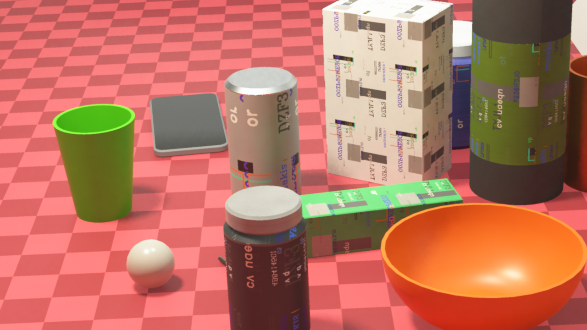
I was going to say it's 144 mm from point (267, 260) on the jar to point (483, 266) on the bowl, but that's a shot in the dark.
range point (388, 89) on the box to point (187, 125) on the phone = 274 mm
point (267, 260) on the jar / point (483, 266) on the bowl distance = 209 mm
